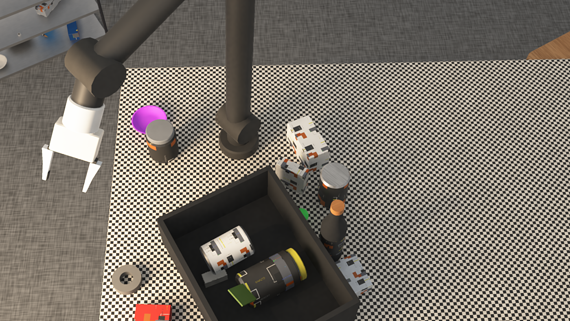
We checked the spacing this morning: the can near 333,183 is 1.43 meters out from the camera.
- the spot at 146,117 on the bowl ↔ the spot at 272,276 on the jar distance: 0.5 meters.
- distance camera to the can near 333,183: 1.43 meters.
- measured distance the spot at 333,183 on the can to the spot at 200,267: 0.31 meters.
